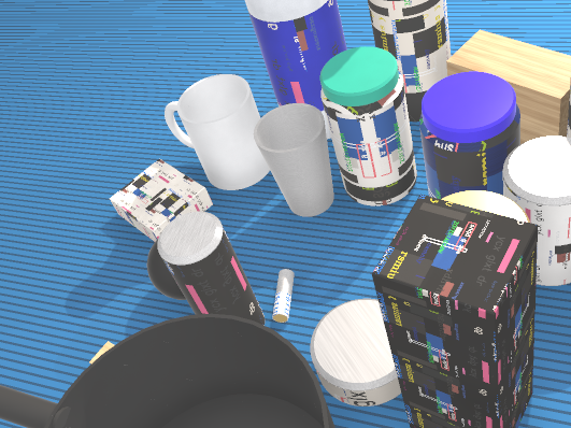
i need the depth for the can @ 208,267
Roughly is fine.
Looks like 54 cm.
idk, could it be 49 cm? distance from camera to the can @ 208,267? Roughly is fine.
Somewhere near 54 cm.
